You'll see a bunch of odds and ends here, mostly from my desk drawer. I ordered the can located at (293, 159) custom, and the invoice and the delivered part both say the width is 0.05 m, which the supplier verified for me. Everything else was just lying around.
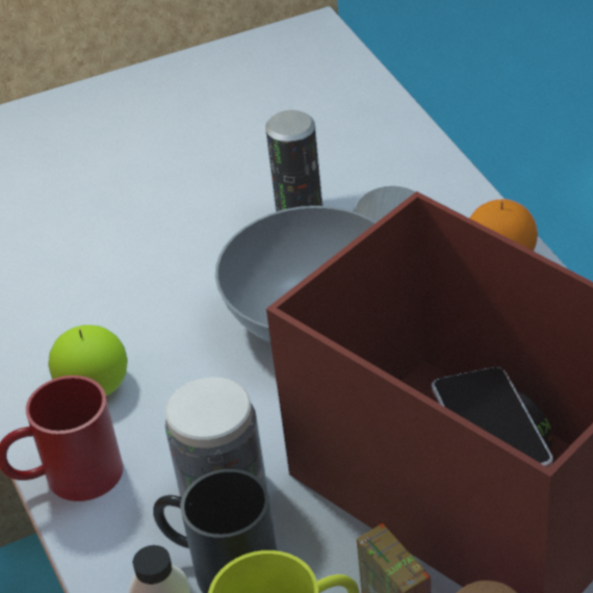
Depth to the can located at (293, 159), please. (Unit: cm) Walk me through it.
Actual span ≈ 5.0 cm, as given
Edge pixels: (269, 162), (318, 156)
Apparent span = √((318 − 269)² + (162 − 156)²) = 49 px
Focal length ≈ 1510 px
Depth = focal length × actual span / apparent span = 1510 × 5.0 / 49 = 154.1 cm
